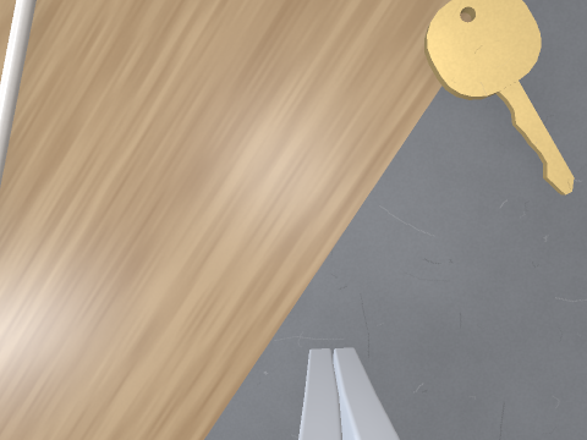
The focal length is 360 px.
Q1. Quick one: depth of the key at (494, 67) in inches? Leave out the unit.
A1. 3.7

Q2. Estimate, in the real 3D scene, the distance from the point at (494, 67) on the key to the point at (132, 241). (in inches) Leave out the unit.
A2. 4.4

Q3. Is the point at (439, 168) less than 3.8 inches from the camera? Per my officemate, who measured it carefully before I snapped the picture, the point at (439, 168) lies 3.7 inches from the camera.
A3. yes

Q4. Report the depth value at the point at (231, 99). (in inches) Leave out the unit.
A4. 3.9

